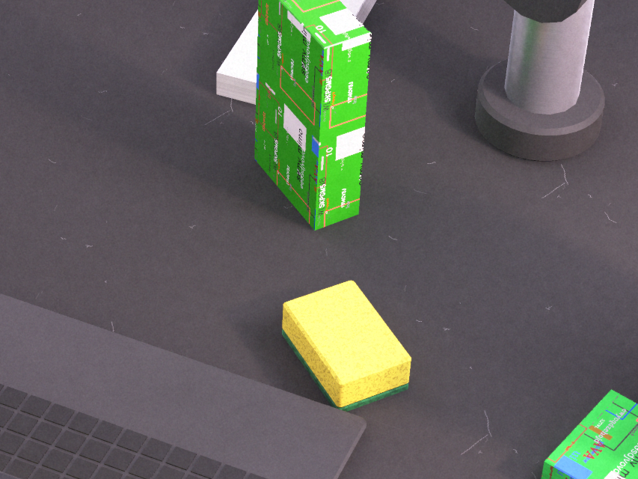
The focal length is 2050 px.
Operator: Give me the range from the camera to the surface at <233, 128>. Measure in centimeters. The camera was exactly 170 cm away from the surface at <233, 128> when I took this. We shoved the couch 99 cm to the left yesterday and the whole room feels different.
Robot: 170
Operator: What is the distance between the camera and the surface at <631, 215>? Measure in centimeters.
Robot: 164
